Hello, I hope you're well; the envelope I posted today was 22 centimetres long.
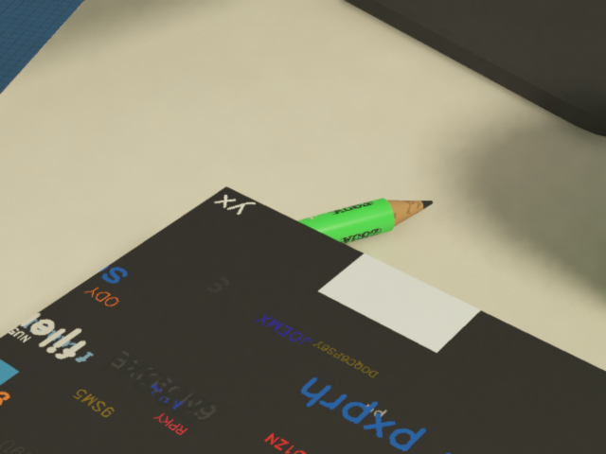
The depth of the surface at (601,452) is 23.4 centimetres.
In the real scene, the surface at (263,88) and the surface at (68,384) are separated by 18.5 centimetres, point to point.
